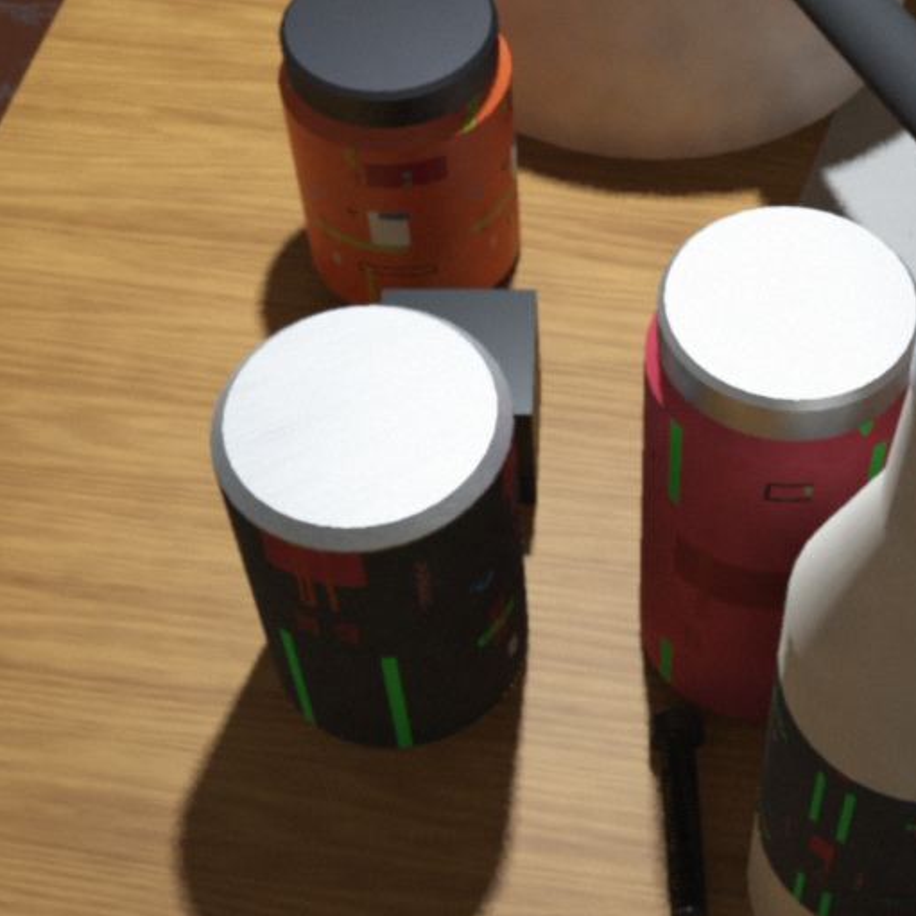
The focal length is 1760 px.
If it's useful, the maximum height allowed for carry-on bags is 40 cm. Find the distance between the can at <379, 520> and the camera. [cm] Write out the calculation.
Physical size ≈ 7.1 cm
Opposite edges: (235, 538), (521, 517)
Size in the image = √((521 − 235)² + (538 − 517)²) = 287 px
Distance = focal length × physical size ÷ size in the image = 1760 × 7.1 ÷ 287 = 43.5 cm
